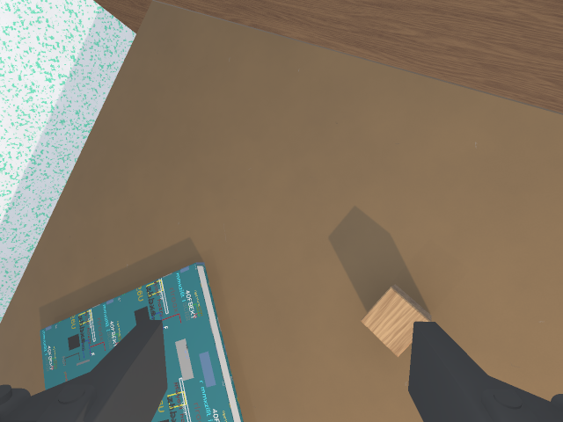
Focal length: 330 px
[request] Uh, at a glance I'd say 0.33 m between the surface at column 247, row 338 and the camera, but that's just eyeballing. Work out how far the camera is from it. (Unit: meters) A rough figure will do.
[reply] 0.29 m
